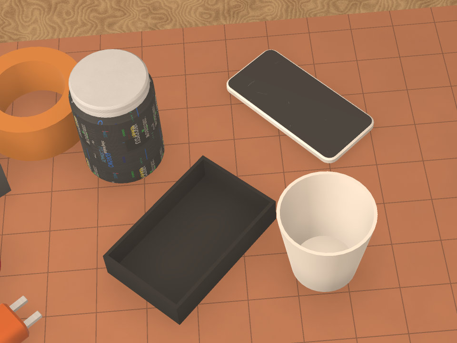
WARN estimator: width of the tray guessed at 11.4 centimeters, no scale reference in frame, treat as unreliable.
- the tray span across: 9.6 centimeters.
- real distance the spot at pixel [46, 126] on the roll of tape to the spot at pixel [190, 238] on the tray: 18.5 centimeters.
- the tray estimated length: 14.9 centimeters.
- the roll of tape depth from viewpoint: 98.2 centimeters.
